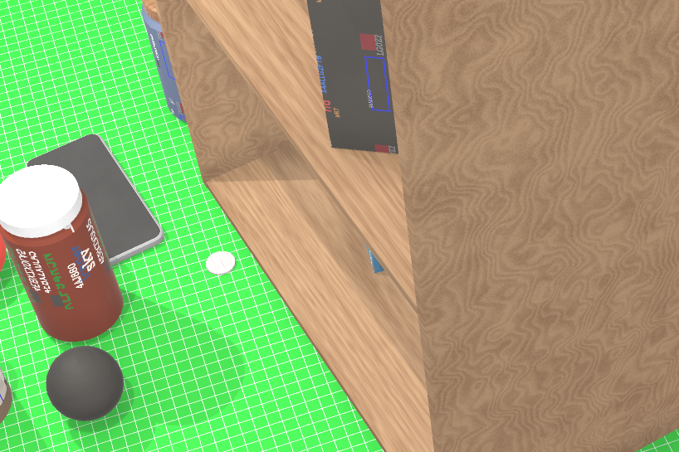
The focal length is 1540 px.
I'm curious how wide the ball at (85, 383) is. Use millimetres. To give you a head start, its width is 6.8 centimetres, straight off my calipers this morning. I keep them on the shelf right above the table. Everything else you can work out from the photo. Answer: 68 mm.
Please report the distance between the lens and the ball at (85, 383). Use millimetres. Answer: 1389 mm.
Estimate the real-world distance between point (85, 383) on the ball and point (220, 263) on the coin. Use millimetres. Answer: 217 mm.
